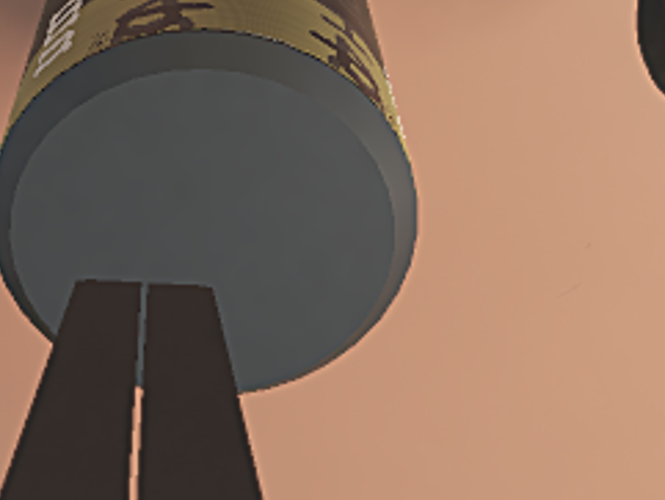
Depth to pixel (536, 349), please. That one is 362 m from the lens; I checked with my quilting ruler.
362 m can't be right. It looks like about 362 mm.
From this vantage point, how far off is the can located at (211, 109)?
Approx. 177 mm.
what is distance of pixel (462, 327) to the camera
Approx. 356 mm.
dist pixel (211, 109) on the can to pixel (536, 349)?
Approx. 204 mm.
